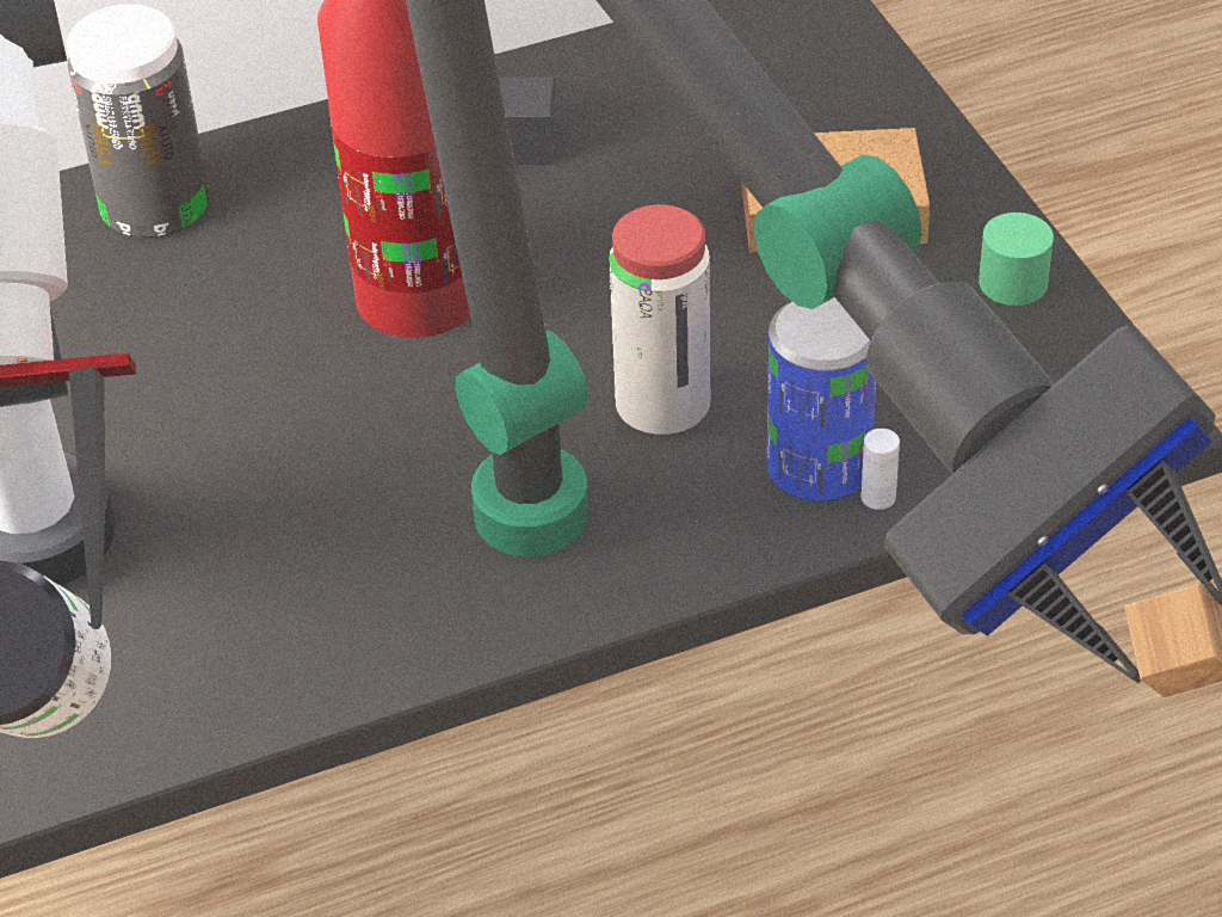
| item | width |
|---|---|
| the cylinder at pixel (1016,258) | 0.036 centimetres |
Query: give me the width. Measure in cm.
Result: It looks closer to 4.6 centimetres, so I'd double-check that 0.036 centimetres.
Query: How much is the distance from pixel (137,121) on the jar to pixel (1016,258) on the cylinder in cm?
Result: 59.4 centimetres
